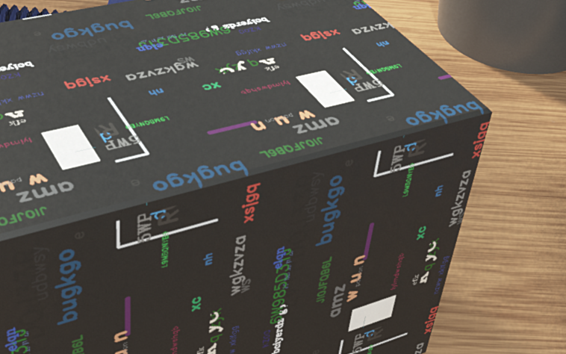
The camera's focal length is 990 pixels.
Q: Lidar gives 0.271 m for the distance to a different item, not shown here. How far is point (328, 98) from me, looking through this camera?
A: roughly 0.199 m
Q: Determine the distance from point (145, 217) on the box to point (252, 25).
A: roughly 0.065 m
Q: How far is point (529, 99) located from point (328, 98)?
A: roughly 0.166 m
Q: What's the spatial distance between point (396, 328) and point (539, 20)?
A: roughly 0.154 m
